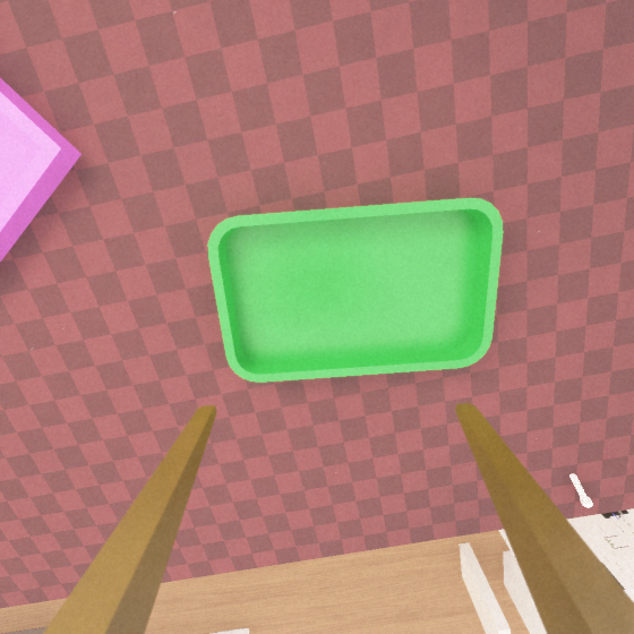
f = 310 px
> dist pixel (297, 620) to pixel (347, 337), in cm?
220
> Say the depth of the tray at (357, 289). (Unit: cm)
20.8
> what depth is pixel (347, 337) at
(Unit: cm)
21.9
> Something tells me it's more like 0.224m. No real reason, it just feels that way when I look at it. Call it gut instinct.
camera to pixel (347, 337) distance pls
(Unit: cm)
21.9
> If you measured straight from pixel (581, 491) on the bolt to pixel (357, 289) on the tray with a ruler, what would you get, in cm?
26
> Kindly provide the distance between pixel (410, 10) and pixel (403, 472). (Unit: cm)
30.9
